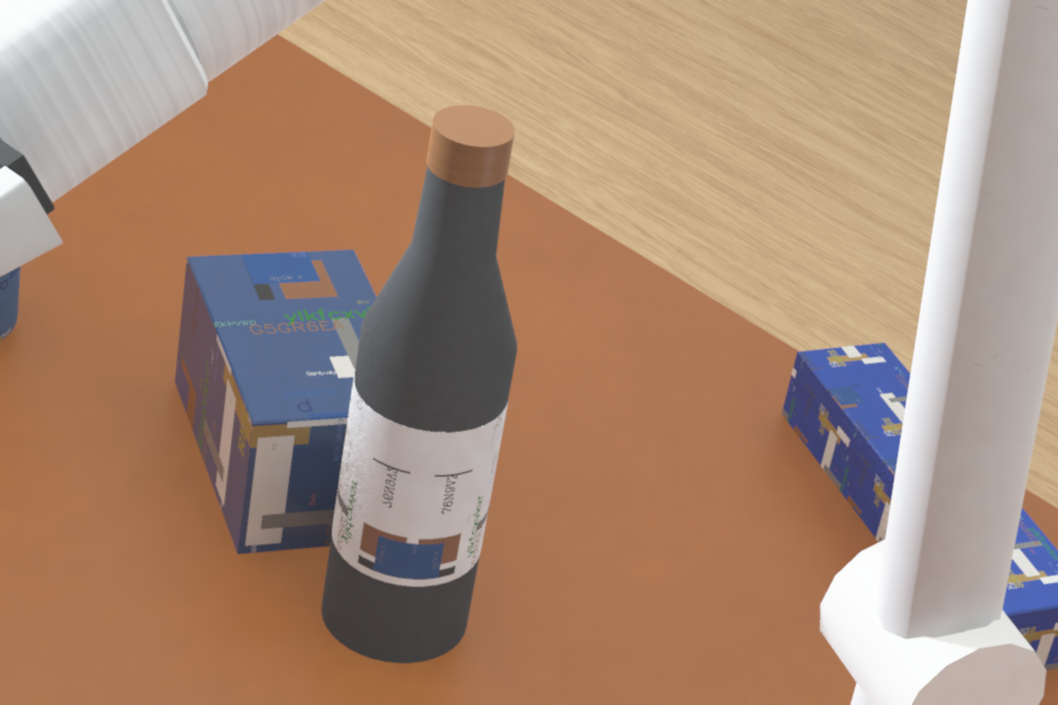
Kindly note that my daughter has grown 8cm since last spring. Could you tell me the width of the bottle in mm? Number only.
59
